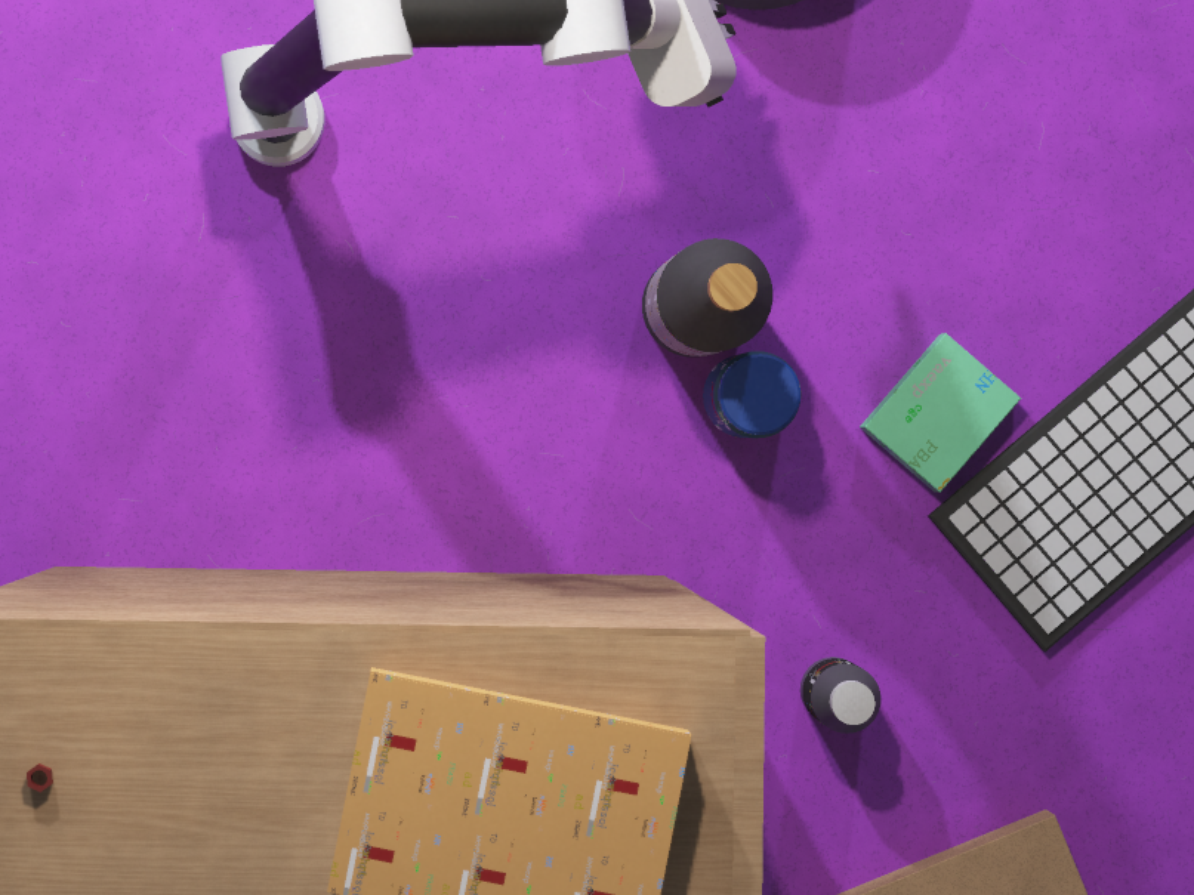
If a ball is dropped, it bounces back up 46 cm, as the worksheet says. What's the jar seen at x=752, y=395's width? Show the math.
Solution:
Depth ≈ 214.2 cm
Endpoints: (703, 394), (799, 394)
Apparent size = 799 - 703 = 96 px
Focal length ≈ 3060 px
Real size = depth × apparent size / focal length = 214.2 × 96 / 3060 = 6.7 cm
